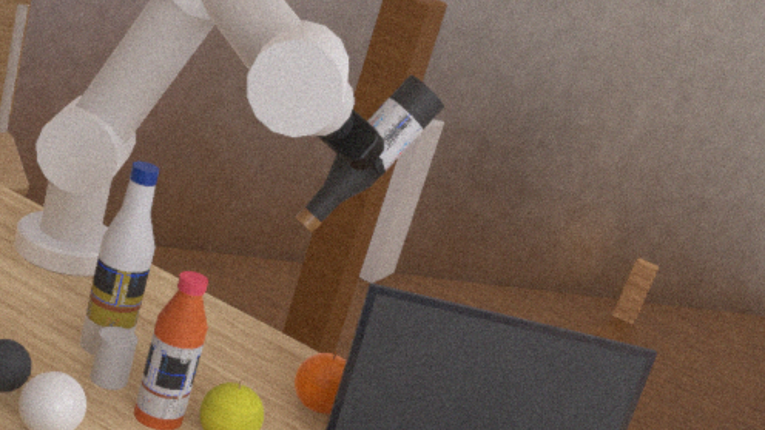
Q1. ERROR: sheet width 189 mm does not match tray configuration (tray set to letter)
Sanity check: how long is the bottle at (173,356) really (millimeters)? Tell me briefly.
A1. Maybe 179 mm.

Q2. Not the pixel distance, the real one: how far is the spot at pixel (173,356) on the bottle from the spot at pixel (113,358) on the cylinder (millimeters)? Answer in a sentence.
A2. The distance is about 101 mm.

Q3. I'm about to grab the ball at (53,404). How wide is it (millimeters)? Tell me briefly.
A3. Something like 65 mm.

